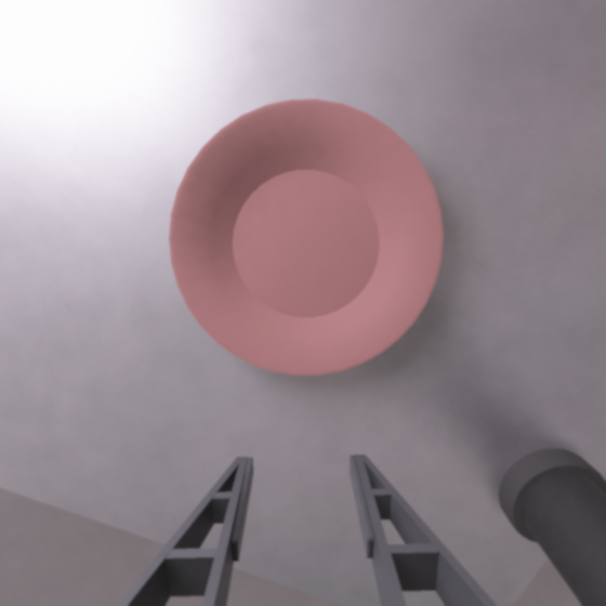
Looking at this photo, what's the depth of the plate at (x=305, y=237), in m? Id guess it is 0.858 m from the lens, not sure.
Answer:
~0.292 m.
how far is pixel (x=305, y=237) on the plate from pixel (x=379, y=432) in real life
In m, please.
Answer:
~0.187 m.
